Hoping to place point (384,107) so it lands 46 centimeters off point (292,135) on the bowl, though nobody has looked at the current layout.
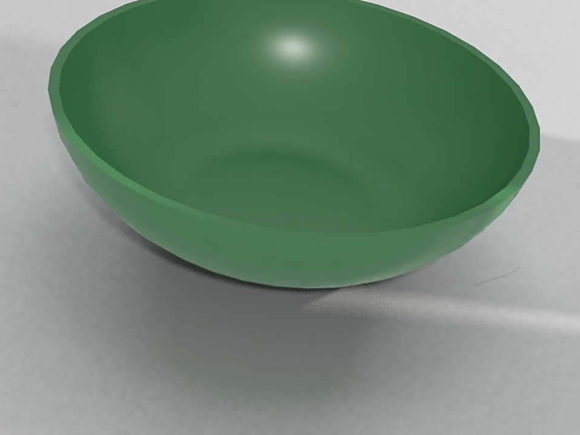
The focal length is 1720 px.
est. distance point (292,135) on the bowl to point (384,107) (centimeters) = 2.9
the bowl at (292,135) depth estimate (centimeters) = 52.8
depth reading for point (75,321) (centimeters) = 44.6
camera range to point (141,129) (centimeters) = 50.7
